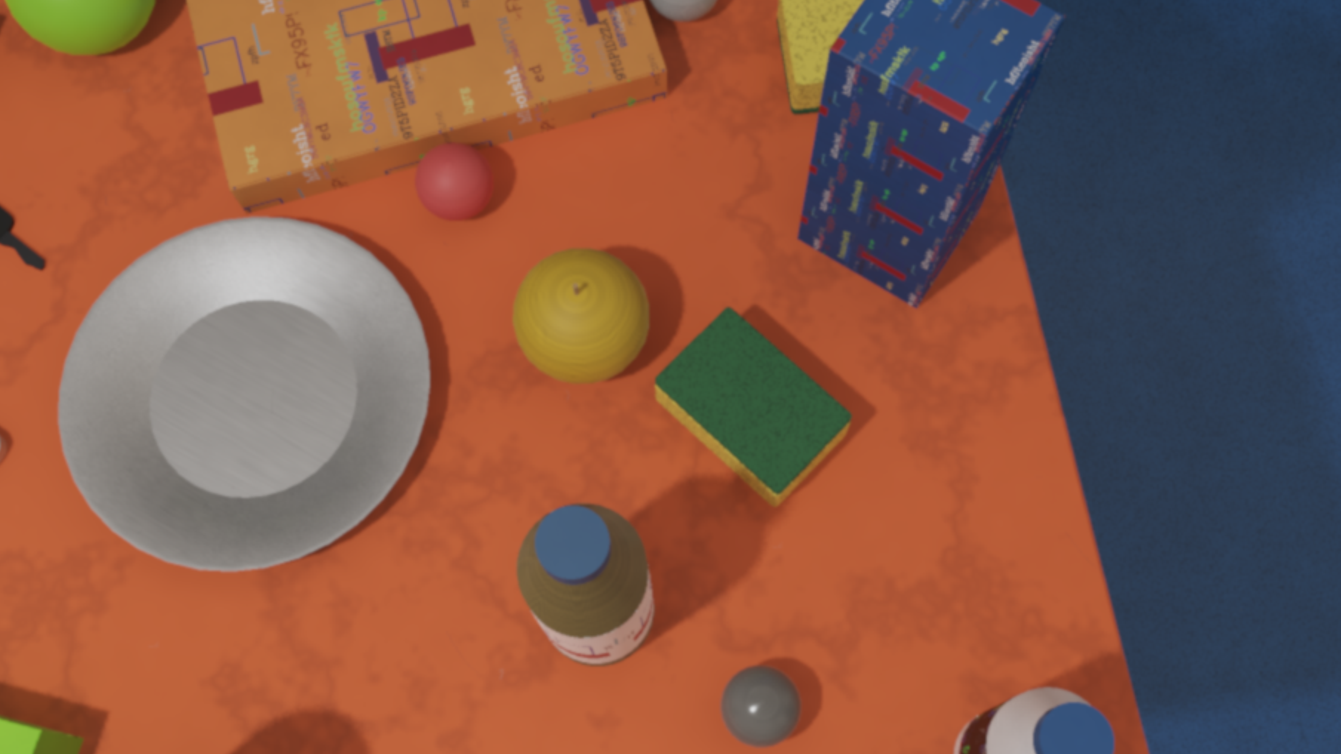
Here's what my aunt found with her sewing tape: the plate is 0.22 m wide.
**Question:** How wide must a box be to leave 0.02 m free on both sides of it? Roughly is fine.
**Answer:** 0.26 m

